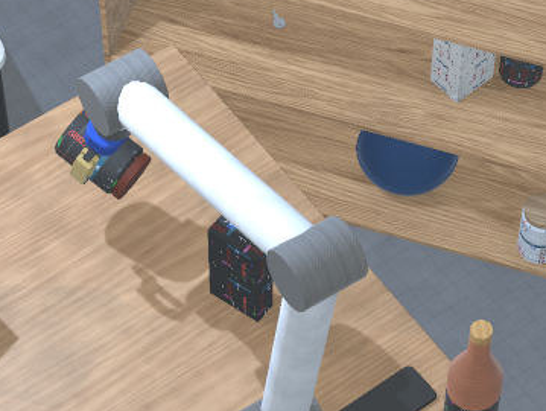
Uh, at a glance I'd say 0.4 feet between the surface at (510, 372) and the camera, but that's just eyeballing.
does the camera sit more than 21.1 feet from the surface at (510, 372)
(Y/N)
N

